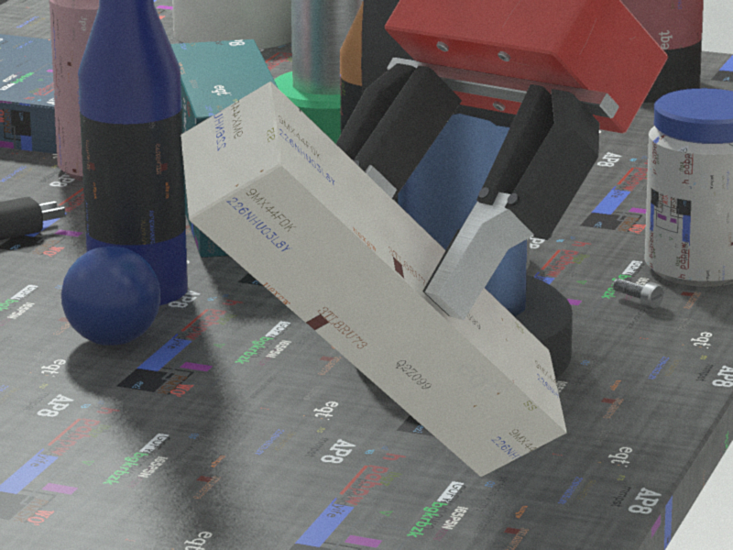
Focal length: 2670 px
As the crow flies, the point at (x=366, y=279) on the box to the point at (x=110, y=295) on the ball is 0.54 m.
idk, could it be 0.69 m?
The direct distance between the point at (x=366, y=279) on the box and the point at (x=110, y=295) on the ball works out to 0.54 m.
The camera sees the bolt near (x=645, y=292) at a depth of 1.57 m.
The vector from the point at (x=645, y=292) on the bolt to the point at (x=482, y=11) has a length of 0.57 m.
